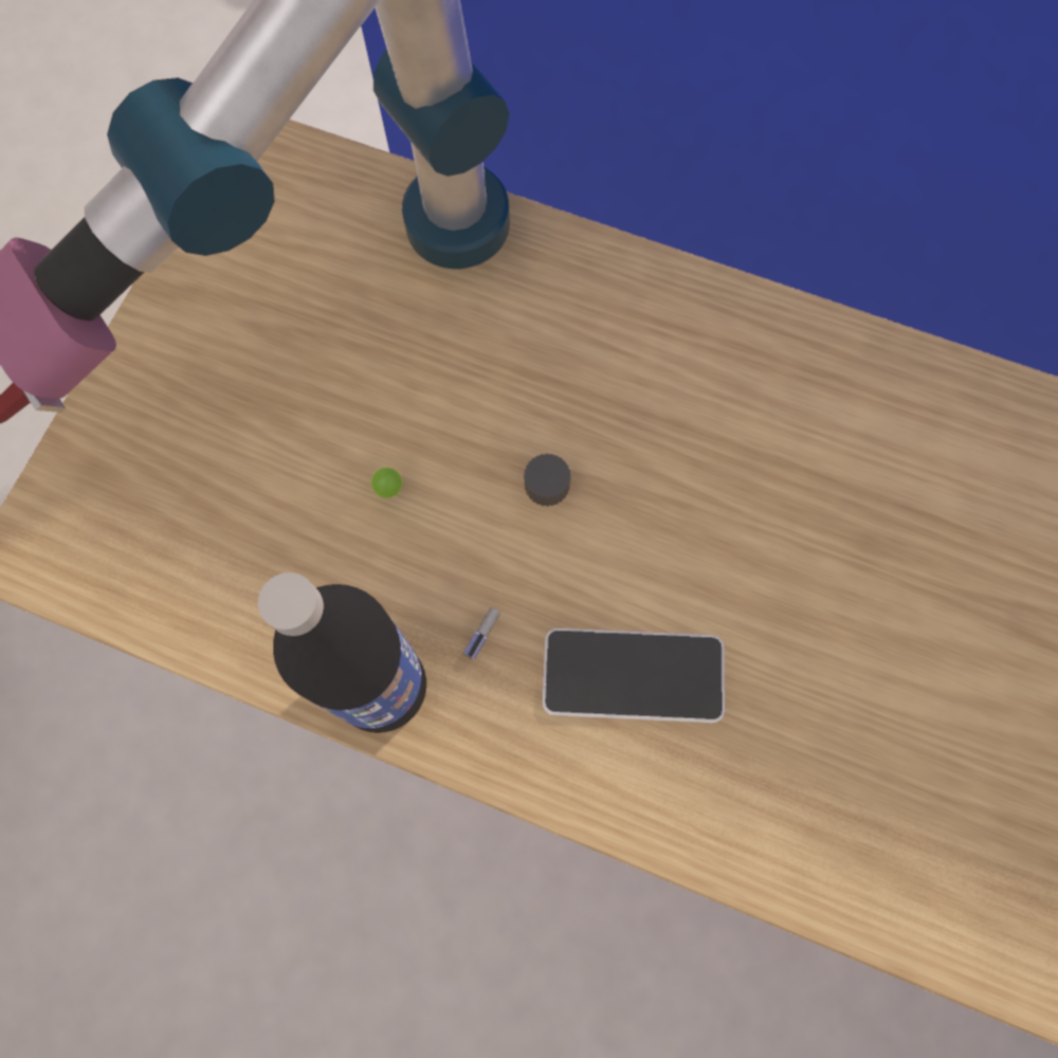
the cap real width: 38mm
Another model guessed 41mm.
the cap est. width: 38mm
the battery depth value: 790mm
